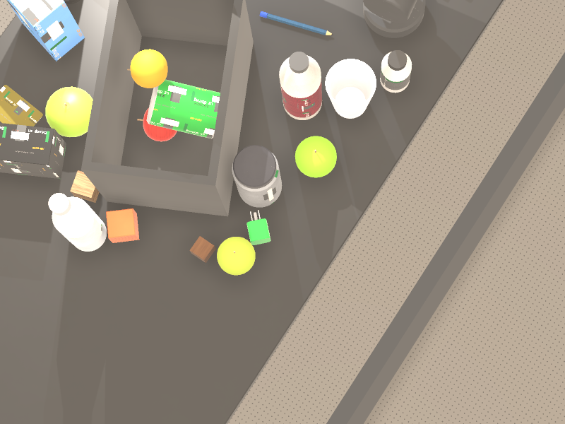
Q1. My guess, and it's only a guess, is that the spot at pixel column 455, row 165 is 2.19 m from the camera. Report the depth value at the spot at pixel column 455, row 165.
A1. 3.04 m

